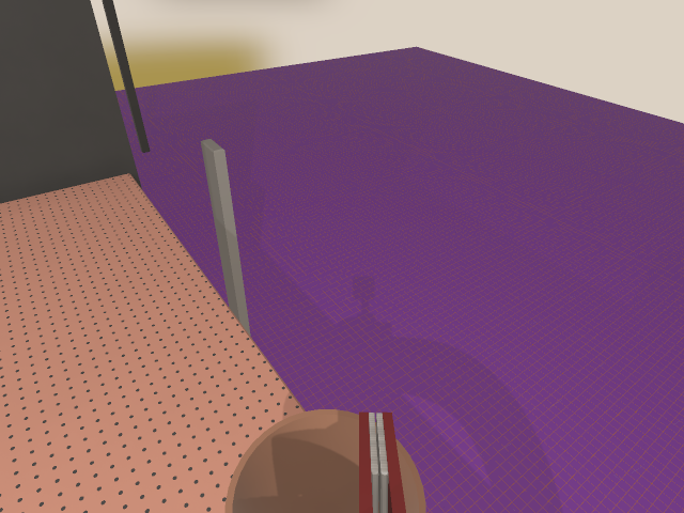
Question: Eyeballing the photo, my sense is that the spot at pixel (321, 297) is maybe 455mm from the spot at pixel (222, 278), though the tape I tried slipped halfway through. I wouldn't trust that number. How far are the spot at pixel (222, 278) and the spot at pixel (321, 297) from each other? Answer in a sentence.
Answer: The direct distance between the spot at pixel (222, 278) and the spot at pixel (321, 297) works out to 445mm.

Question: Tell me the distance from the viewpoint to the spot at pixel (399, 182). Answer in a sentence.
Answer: The depth of the spot at pixel (399, 182) is 2691mm.

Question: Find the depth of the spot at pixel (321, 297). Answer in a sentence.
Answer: The depth of the spot at pixel (321, 297) is 1846mm.

